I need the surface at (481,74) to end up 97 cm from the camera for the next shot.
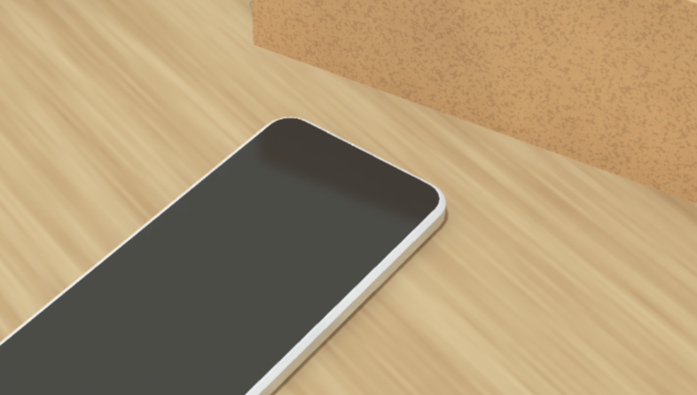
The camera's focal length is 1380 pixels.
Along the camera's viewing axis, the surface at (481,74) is 46.3 cm out.
